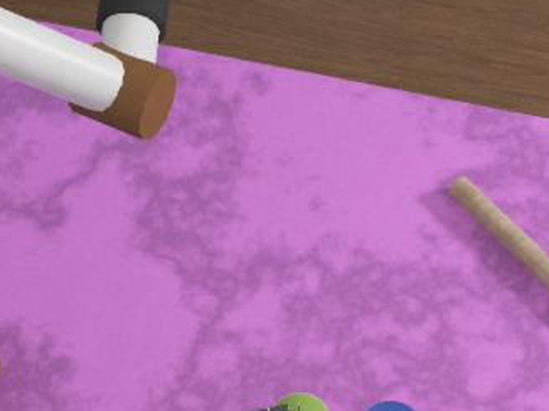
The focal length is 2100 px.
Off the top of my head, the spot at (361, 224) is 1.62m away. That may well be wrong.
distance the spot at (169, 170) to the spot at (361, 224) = 0.22m
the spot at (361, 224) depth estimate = 2.23m
